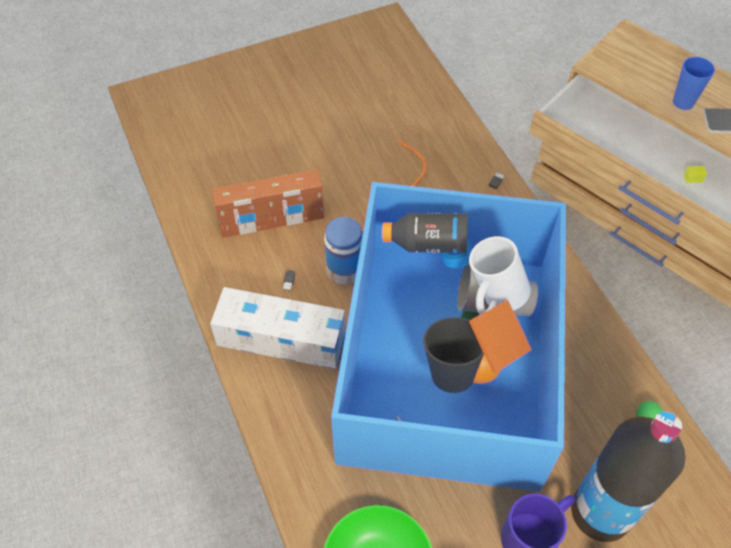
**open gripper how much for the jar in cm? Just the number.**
5.5

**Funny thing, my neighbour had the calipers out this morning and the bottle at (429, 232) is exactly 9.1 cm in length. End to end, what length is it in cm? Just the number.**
9.1

